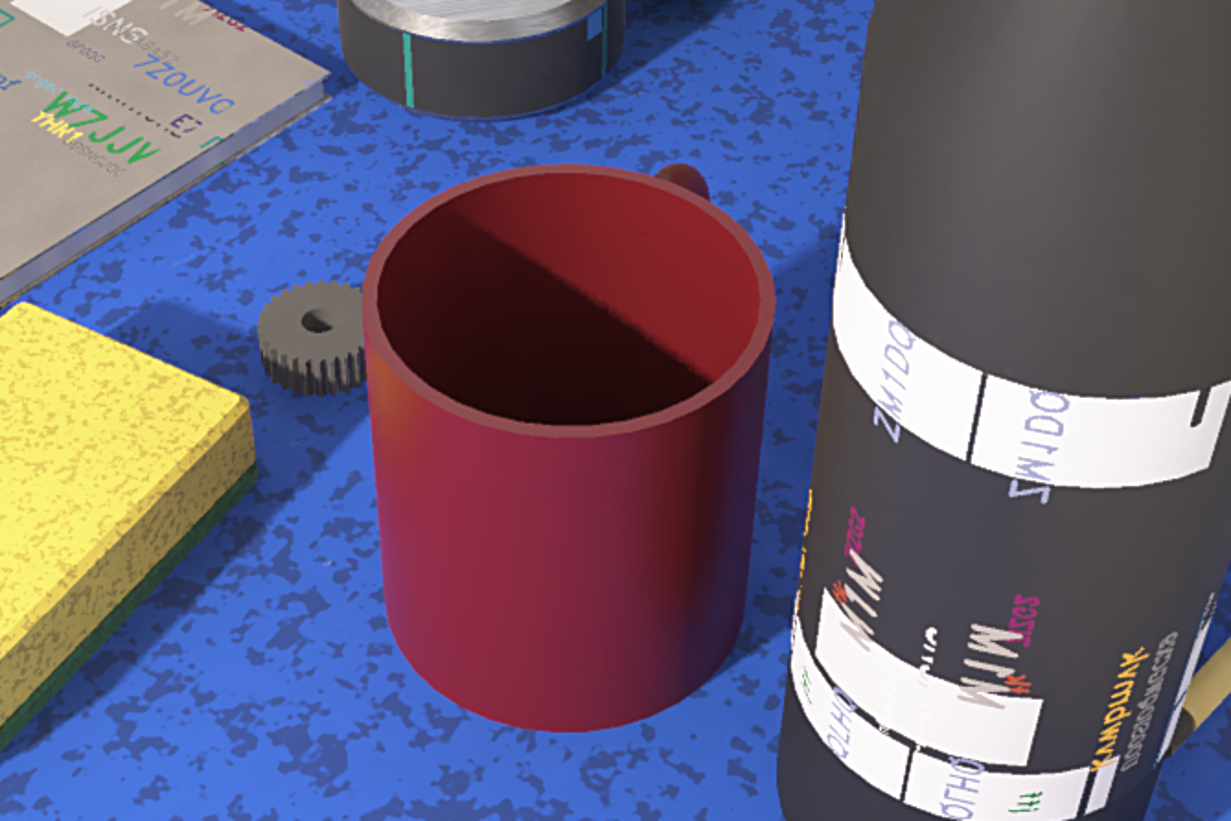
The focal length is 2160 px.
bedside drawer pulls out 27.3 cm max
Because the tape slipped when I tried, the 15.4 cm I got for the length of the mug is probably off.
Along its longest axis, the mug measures 12.1 cm.
